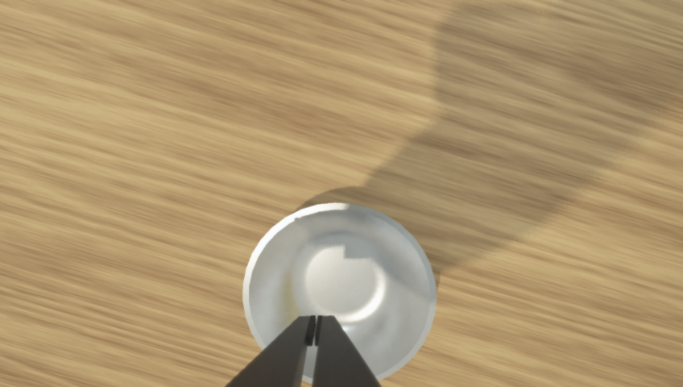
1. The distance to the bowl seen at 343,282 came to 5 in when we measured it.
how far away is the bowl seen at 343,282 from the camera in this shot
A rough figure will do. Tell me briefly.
It's 5 in away.
